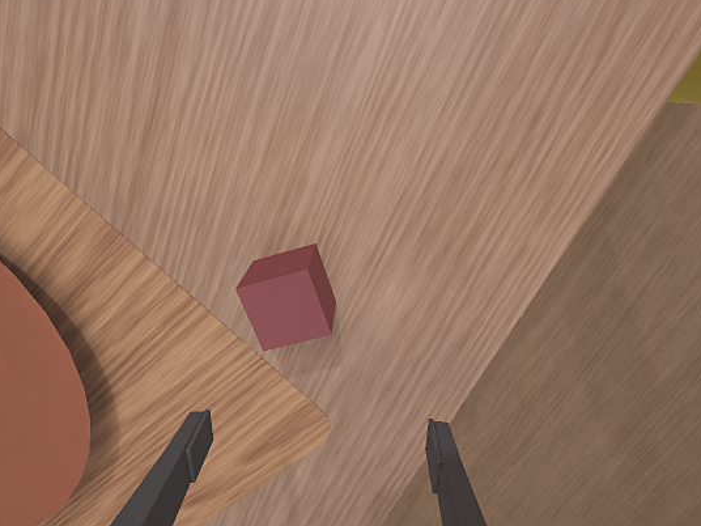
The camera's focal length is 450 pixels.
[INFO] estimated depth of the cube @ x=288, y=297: 17.1 cm
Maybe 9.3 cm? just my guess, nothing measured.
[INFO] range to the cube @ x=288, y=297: 17.1 cm
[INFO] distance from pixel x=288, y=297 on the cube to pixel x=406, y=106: 8.5 cm
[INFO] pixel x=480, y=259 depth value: 19.3 cm
